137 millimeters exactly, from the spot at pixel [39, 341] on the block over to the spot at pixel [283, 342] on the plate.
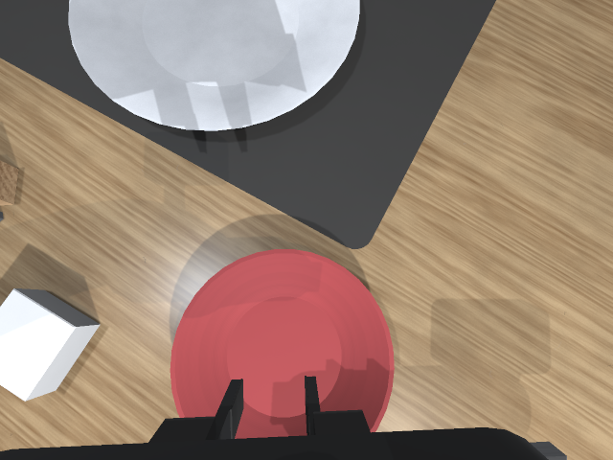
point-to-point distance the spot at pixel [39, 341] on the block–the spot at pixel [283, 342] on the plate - 137 millimeters
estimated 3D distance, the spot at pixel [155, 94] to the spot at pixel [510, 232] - 267 millimeters
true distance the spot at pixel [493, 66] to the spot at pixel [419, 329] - 210 millimeters
